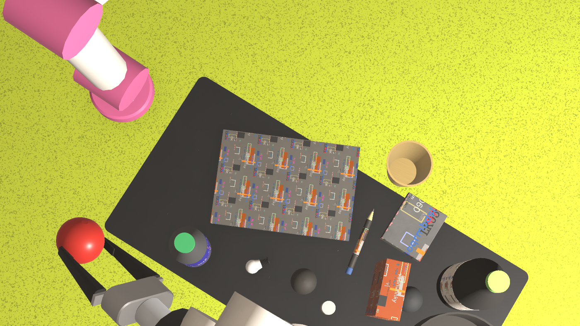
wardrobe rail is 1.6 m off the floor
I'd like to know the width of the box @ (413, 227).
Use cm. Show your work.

Depth ≈ 165.0 cm
Edge pixels: (394, 215), (433, 239)
Span in pixels = sqrt((433 - 394)^2 + (239 - 215)^2) = 46 px
Focal length ≈ 1010 px
Real span = depth * span in pixels / focal length = 165.0 * 46 / 1010 = 7.5 cm
